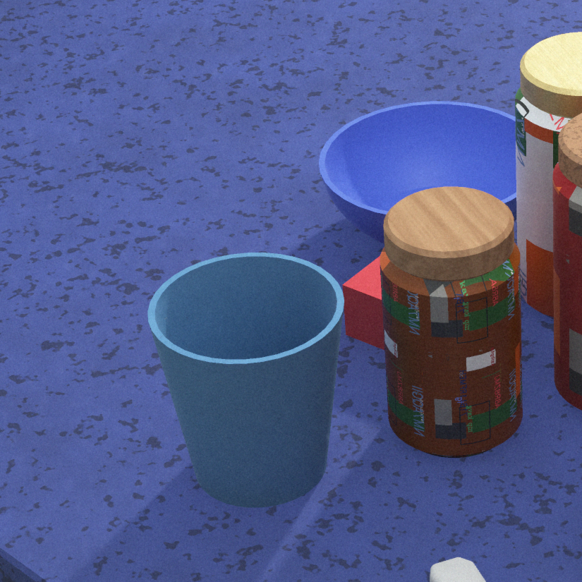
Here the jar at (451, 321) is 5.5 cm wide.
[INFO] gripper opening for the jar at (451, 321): 5.5 cm.
